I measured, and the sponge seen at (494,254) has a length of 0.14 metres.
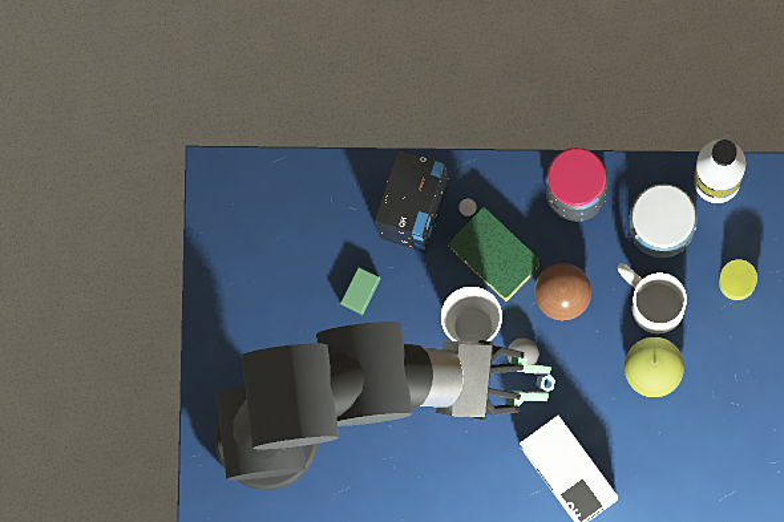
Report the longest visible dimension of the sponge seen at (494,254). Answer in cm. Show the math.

Actual size ≈ 14.0 cm, as given
There's nothing to calculate: the length is 14.0 cm.
